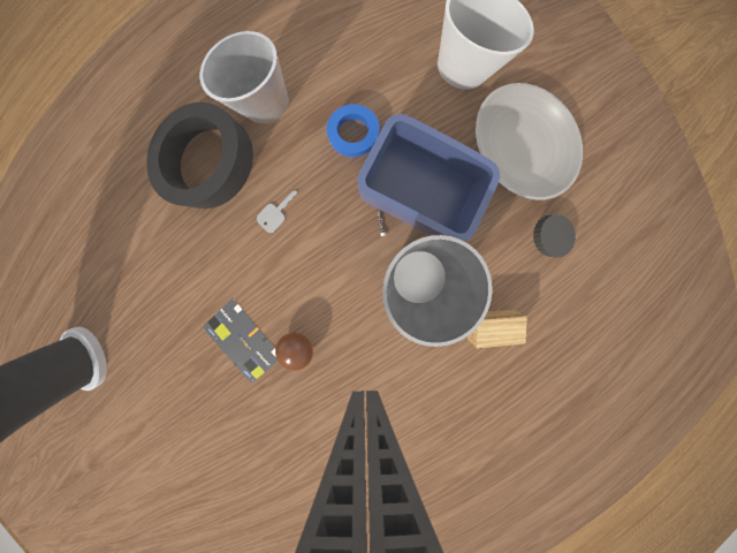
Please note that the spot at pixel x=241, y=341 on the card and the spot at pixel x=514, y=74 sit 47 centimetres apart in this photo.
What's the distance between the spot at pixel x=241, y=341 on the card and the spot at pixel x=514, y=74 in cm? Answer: 47 centimetres.
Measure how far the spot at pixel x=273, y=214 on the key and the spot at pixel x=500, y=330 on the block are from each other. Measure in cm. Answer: 27.9 centimetres.
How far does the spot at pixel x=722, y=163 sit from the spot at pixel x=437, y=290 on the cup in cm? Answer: 205.3 centimetres.
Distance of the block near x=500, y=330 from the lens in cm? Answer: 35.3 centimetres.
